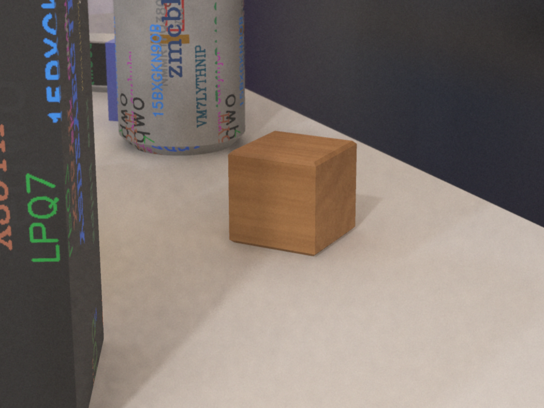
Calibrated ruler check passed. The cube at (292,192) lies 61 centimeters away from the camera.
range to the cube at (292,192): 61 centimeters
